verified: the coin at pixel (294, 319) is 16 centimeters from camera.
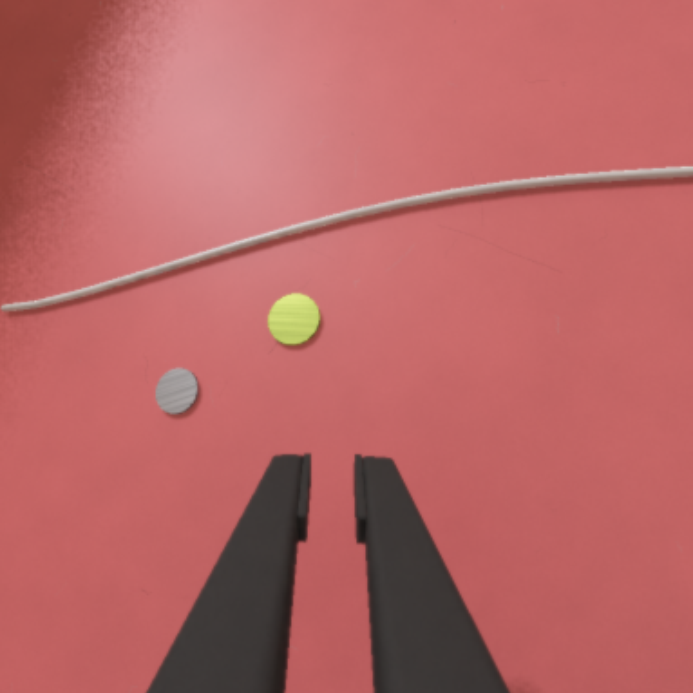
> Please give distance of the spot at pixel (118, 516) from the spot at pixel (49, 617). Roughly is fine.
4 centimeters
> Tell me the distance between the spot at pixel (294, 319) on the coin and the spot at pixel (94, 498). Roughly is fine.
10 centimeters
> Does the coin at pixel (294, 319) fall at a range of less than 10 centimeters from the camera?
No
